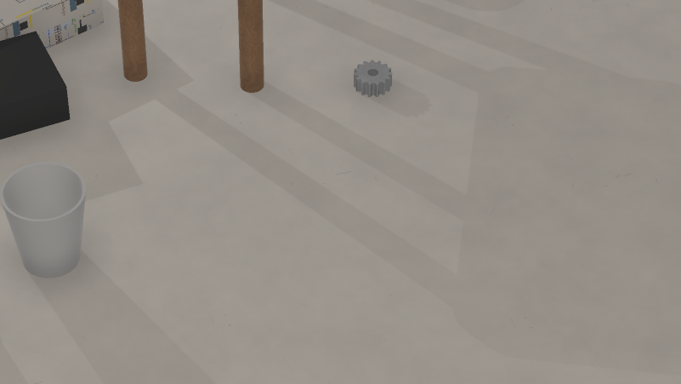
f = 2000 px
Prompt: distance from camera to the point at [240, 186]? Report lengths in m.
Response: about 2.16 meters

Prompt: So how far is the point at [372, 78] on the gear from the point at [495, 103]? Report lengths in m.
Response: about 0.14 meters

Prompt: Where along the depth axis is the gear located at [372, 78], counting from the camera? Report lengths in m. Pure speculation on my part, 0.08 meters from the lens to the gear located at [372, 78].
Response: about 2.26 meters

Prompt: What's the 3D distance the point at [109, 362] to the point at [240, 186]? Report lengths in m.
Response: about 0.28 meters

